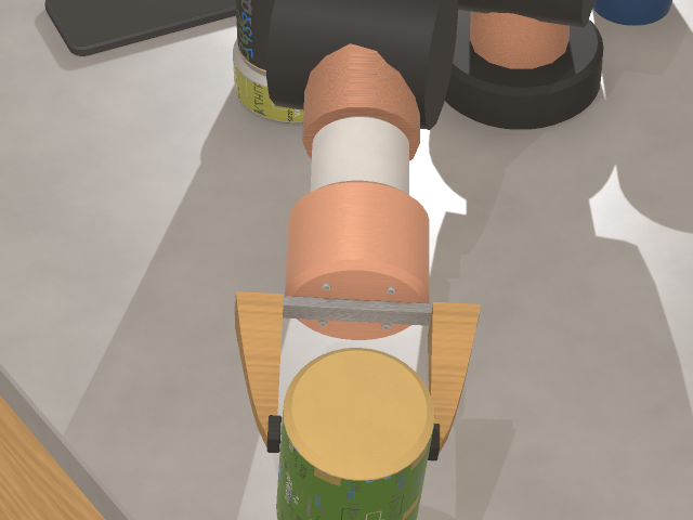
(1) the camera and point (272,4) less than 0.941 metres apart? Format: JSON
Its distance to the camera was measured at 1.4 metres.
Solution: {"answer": false}
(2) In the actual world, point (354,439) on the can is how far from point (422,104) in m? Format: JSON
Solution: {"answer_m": 0.242}
